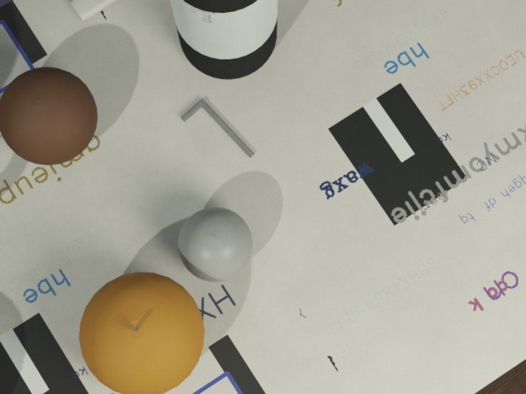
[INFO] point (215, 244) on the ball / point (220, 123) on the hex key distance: 89 mm
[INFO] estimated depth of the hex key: 696 mm
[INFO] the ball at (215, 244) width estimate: 42 mm
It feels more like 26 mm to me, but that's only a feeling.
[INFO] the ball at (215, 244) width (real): 42 mm
